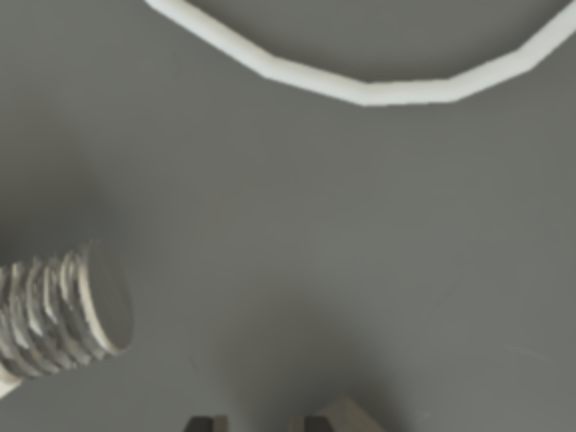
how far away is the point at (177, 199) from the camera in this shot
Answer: 7.7 in.
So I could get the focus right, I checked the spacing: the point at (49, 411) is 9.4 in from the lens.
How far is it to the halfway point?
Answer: 4.7 in.
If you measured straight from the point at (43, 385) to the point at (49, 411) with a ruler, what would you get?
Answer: 0.3 in.
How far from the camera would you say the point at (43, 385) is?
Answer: 9.2 in.
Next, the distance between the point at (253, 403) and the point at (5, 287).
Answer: 3.2 in.
